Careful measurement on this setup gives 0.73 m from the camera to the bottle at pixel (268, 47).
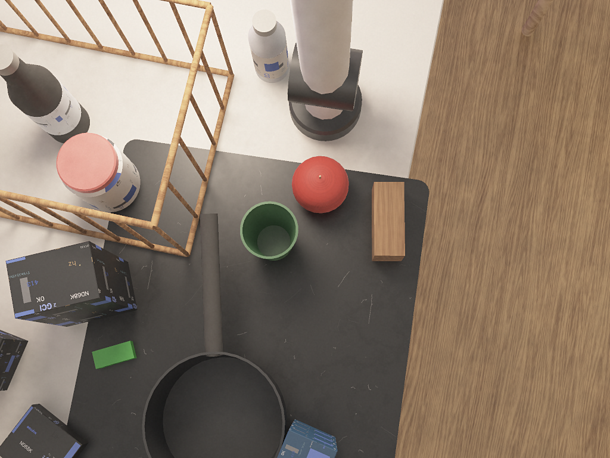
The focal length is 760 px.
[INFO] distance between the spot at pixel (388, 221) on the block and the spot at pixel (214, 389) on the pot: 0.24 m
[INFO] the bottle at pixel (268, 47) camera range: 0.73 m
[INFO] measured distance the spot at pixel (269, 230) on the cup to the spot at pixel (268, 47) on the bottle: 0.184 m
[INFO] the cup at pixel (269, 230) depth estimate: 0.779 m
